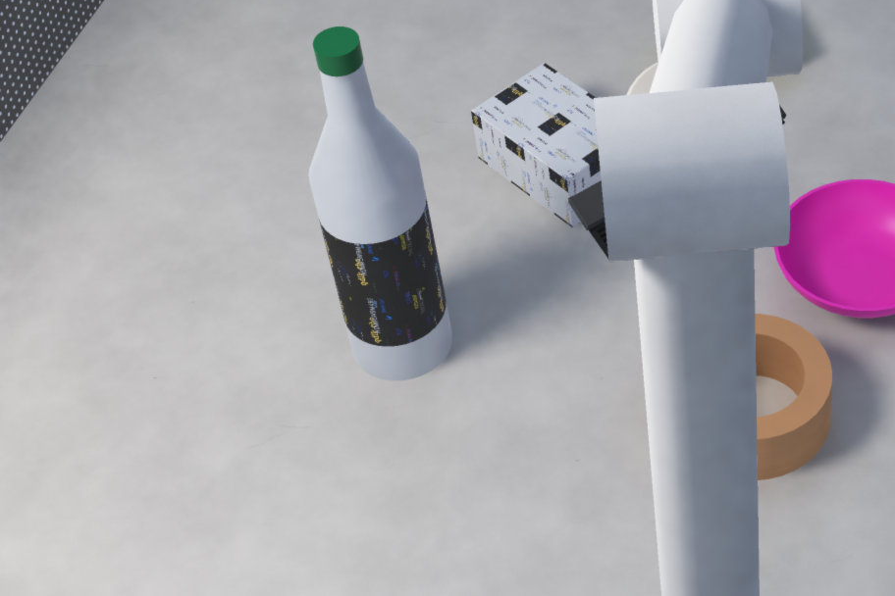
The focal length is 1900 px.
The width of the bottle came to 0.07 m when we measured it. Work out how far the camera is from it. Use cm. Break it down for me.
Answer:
True size ≈ 7.0 cm, as given
Endpoints: (318, 216), (424, 190)
Size in pixels = √((424 - 318)² + (216 - 190)²) = 109 px
Depth = focal length · true size / size in pixels = 1900 · 7.0 / 109 = 122.0 cm
